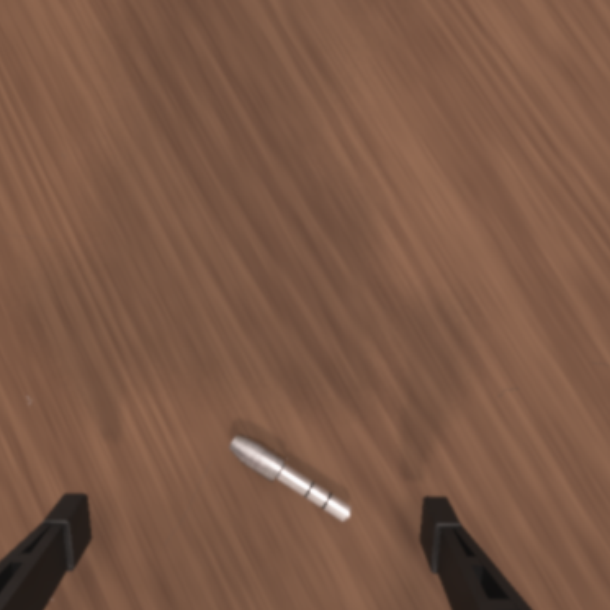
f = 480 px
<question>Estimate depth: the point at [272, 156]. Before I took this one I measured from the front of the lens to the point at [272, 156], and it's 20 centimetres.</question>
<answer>20 centimetres</answer>
